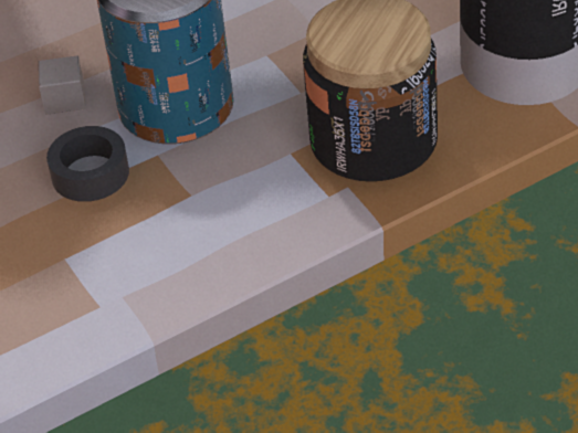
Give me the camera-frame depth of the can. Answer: Somewhere near 1.037 m.
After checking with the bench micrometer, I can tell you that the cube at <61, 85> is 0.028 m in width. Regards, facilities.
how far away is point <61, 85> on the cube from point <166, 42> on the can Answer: 0.109 m
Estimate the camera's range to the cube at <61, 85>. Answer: The depth is 1.121 m.
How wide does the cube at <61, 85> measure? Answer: 0.028 m wide.
